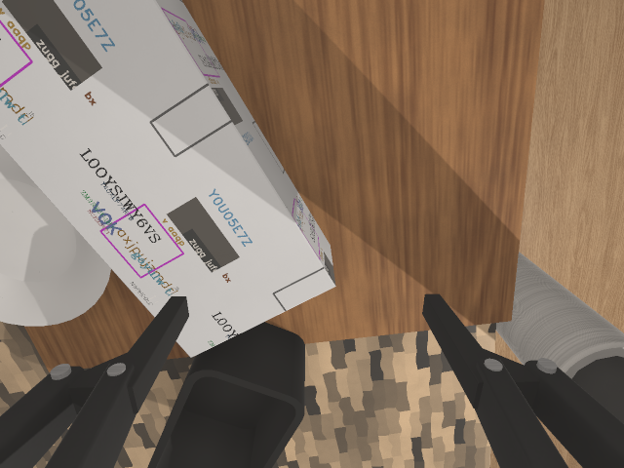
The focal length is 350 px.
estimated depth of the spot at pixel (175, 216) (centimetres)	20.3
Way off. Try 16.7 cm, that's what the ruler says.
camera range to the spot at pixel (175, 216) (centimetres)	16.7
